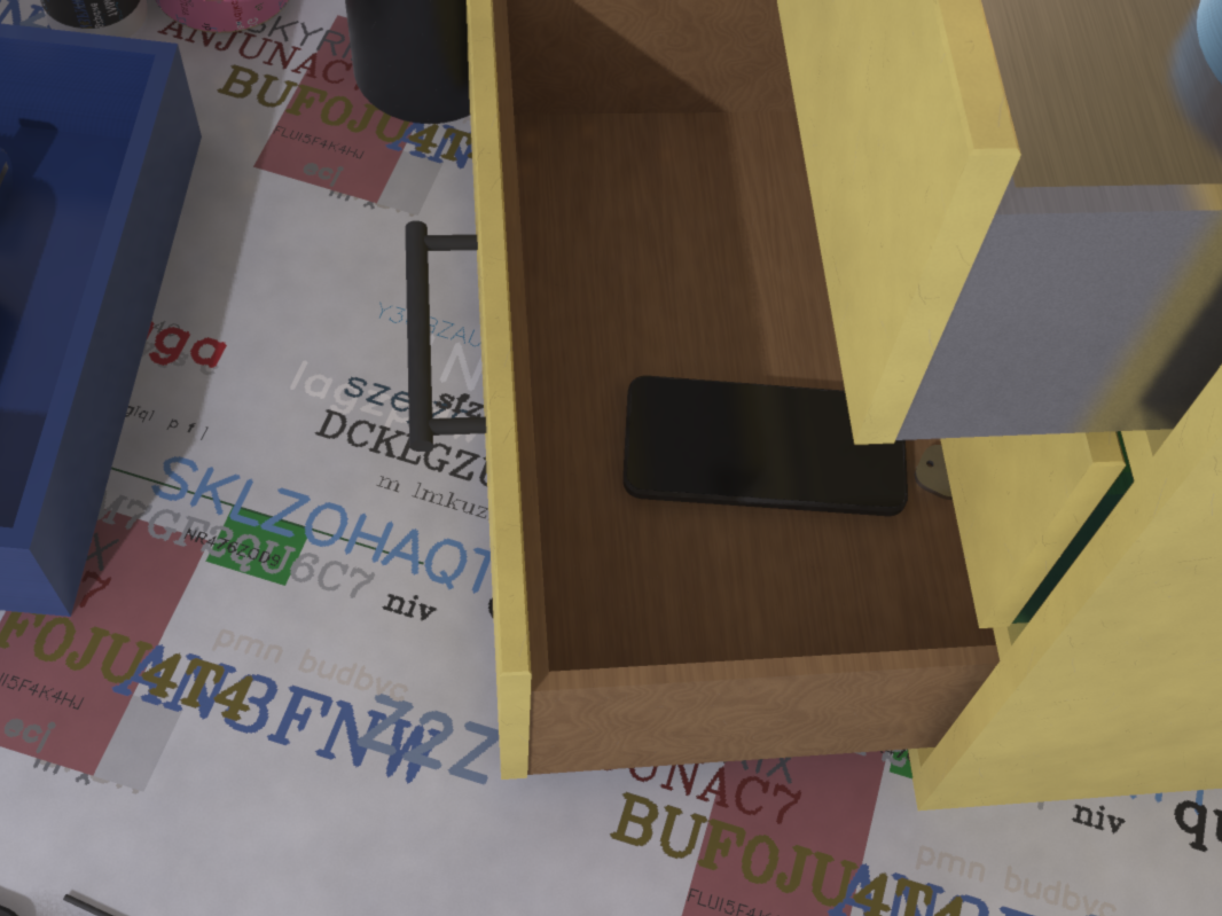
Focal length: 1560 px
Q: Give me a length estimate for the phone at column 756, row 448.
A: ~14.6 cm
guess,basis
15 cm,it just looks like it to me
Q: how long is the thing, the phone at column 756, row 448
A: ~14.6 cm
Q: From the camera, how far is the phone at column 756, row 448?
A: ~80 cm
